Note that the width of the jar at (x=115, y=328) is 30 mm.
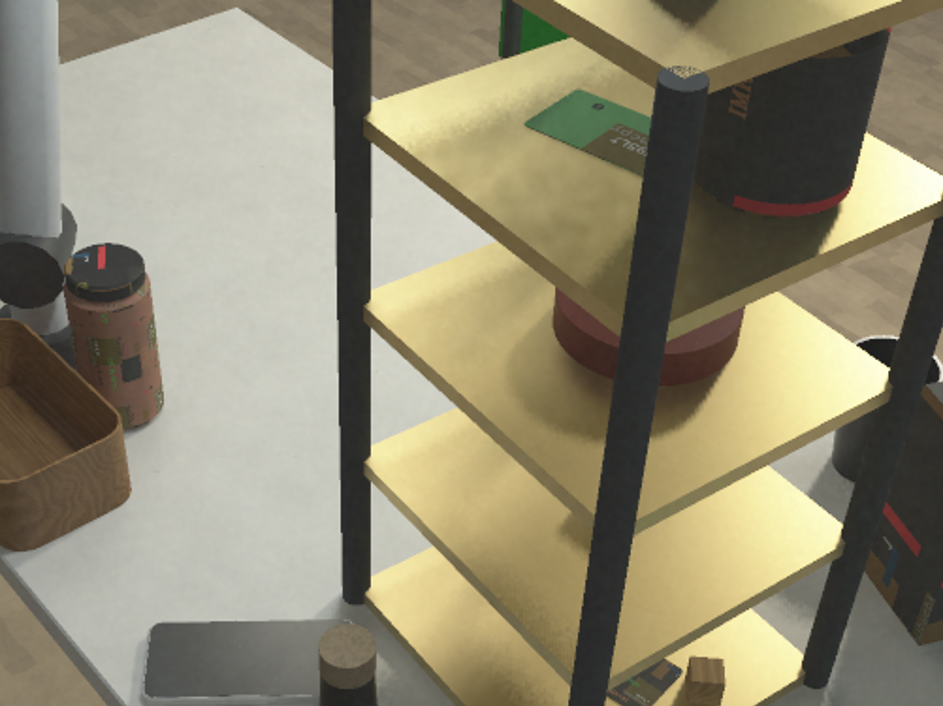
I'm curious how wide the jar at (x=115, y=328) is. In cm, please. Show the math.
Physical span = 3.0 cm (given)
So the width is 3.0 cm.
